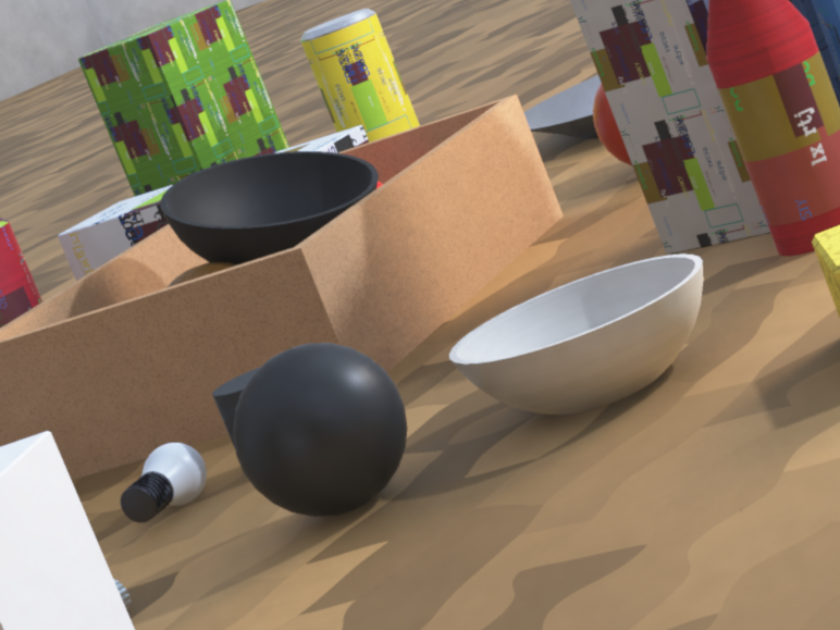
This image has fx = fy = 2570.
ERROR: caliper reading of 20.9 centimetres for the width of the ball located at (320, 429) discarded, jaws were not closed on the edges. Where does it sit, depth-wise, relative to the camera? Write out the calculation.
Actual span ≈ 6.5 cm
Edges: (240, 461), (400, 397)
Apparent span = √((400 − 240)² + (461 − 397)²) = 172 px
Depth = focal length × actual span / apparent span = 2570 × 6.5 / 172 = 97.1 cm
